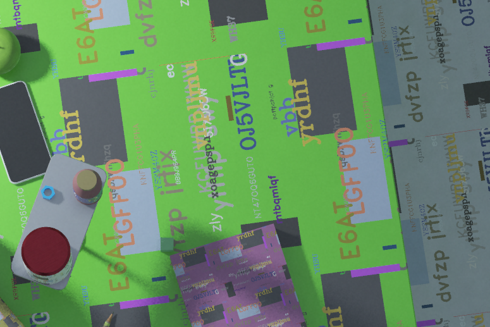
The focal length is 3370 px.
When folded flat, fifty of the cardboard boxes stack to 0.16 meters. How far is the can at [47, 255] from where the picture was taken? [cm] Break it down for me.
Real span ≈ 7.3 cm
Edges: (23, 262), (70, 248)
Span in the image = √((70 - 23)² + (262 - 248)²) = 49 px
Distance from the camera = focal length · real span / span in the image = 3370 · 7.3 / 49 = 502.1 cm
